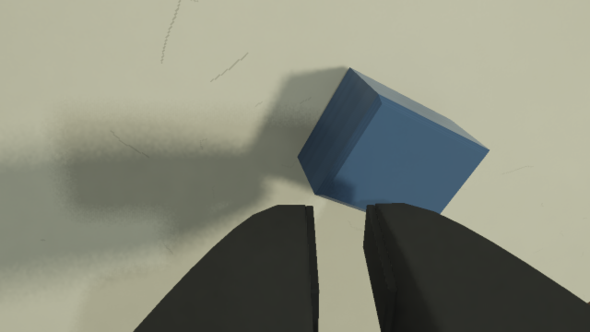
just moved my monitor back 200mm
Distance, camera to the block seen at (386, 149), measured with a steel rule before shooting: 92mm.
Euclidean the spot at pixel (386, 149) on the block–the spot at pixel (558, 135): 71mm
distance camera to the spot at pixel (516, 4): 104mm
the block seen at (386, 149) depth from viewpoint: 92mm
